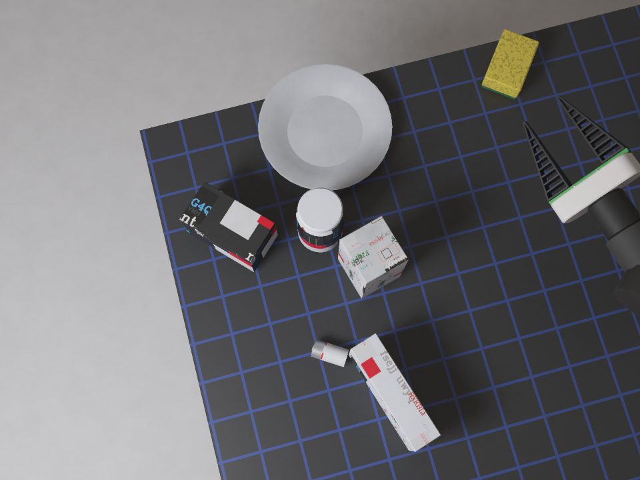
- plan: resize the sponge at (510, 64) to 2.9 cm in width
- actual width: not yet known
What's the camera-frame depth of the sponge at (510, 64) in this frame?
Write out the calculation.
Actual span ≈ 5.8 cm
Opposite edges: (492, 57), (528, 71)
Apparent span = sqrt((528 - 492)^2 + (71 - 57)^2) = 39 px
Focal length ≈ 840 px
Depth = focal length * actual span / apparent span = 840 * 5.8 / 39 = 124.9 cm
